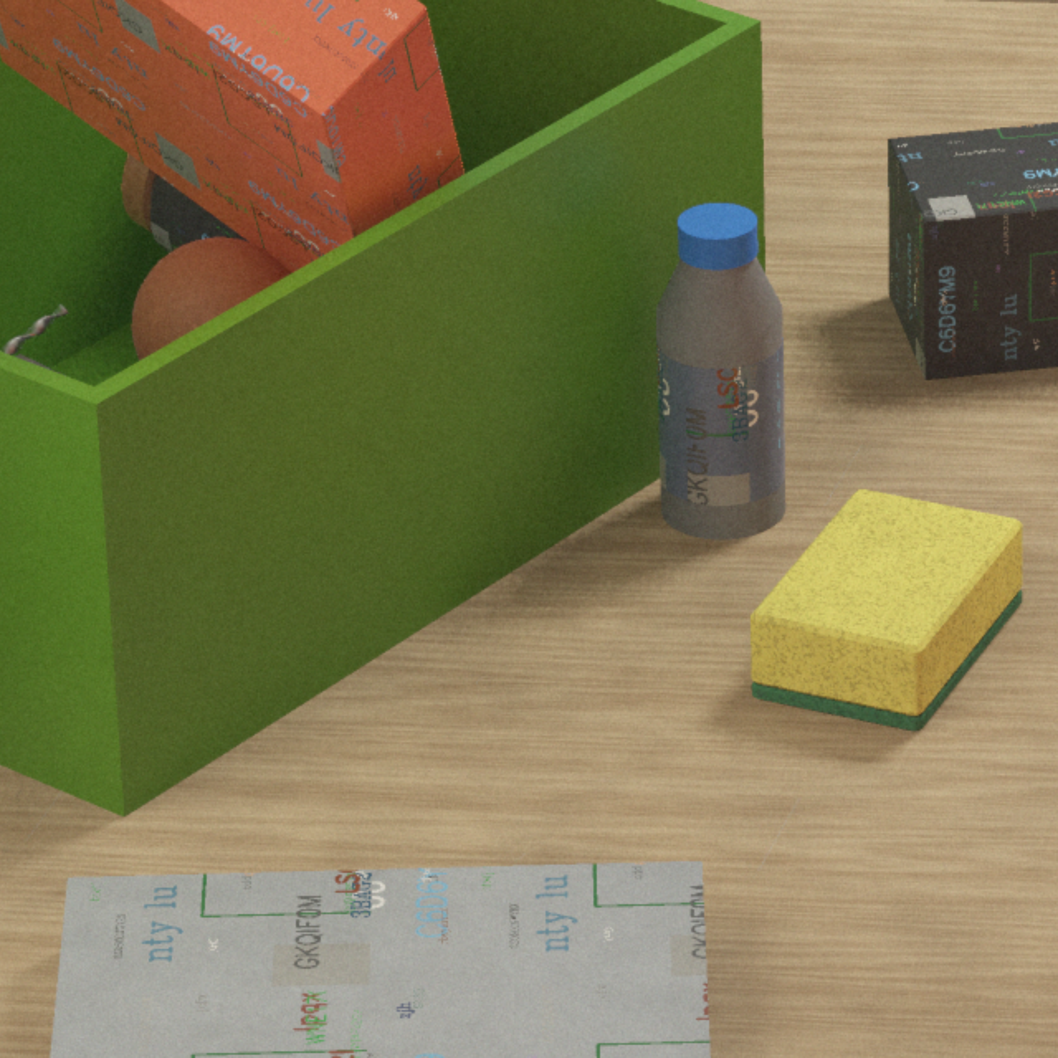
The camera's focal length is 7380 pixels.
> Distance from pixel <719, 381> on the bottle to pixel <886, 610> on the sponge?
Around 0.14 metres.
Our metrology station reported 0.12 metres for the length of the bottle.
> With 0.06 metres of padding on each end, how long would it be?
0.24 metres.
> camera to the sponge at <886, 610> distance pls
Around 2.49 metres.
